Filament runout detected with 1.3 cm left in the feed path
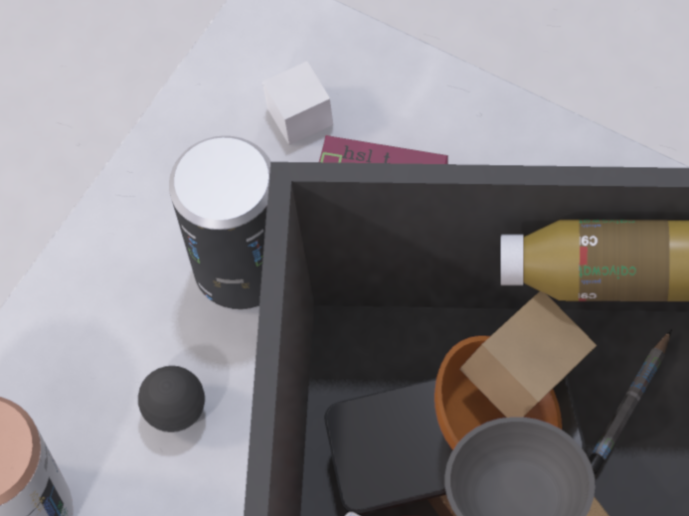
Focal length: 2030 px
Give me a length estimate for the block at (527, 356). The span of the block at (527, 356) along its longest direction is 6.9 cm.
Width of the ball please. The ball has a width of 4.2 cm.
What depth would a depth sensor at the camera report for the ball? The ball is at a depth of 127.4 cm.
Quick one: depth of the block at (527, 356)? The distance from the camera to the block at (527, 356) is 119.5 cm.
